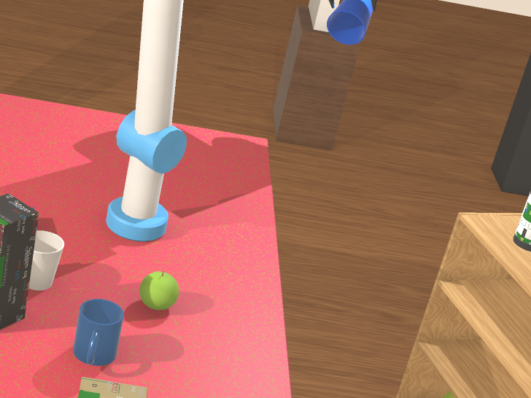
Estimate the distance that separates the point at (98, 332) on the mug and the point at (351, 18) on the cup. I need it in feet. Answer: 3.2 ft.
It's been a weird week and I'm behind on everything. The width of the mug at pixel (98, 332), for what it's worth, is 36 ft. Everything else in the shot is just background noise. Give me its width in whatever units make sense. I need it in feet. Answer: I think there's been a mix-up: it looks like 0.2 ft, not 36 ft.
